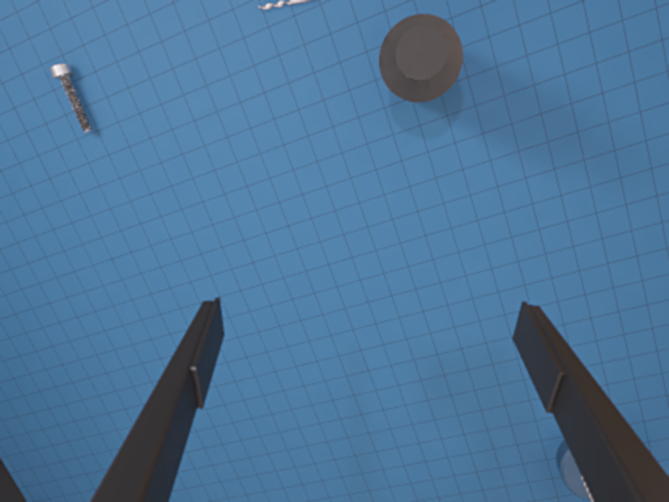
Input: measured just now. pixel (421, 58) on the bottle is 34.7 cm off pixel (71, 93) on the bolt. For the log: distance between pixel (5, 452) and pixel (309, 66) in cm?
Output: Straight line: 59.6 centimetres.
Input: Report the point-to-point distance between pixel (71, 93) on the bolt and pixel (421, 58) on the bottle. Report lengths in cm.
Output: Using the given value, 34.7 centimetres.
